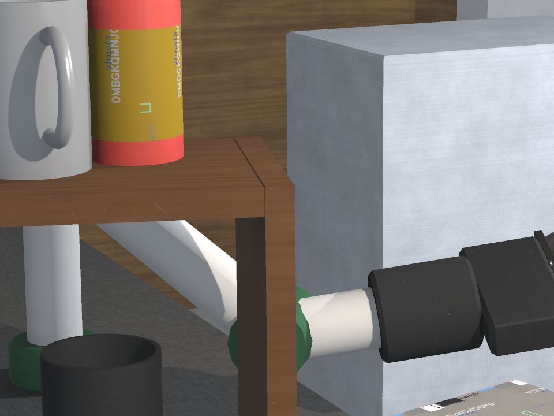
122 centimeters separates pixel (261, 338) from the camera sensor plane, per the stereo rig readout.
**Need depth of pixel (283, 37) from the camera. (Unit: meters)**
It's 4.874 metres away.

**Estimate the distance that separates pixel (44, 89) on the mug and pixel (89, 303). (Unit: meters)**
0.682 metres

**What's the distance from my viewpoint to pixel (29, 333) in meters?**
1.581 metres.

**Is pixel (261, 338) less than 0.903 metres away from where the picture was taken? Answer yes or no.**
No.

